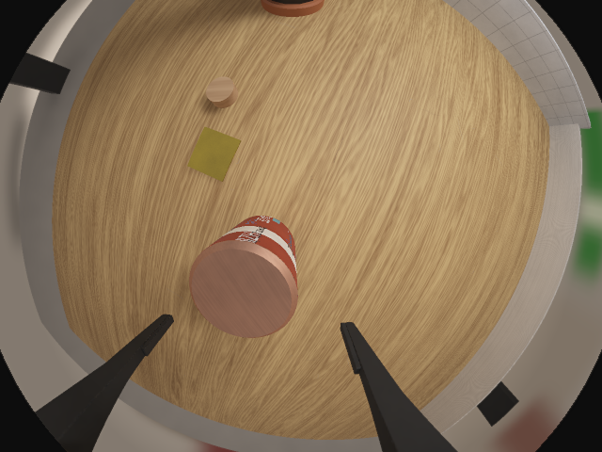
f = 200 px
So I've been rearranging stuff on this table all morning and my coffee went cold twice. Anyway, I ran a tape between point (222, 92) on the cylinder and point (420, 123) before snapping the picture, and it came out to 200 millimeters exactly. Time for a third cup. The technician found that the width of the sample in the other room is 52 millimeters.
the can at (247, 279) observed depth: 96 millimeters
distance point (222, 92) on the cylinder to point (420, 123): 200 millimeters
